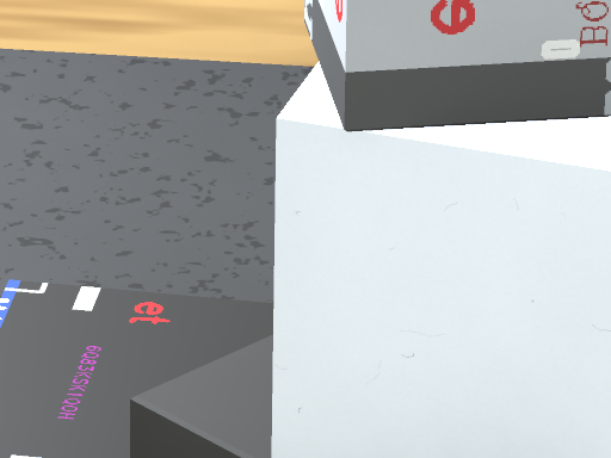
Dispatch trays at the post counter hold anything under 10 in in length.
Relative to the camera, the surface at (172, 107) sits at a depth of 57 in.
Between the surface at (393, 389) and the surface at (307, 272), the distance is 1 in.
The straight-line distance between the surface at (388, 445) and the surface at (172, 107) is 11 in.
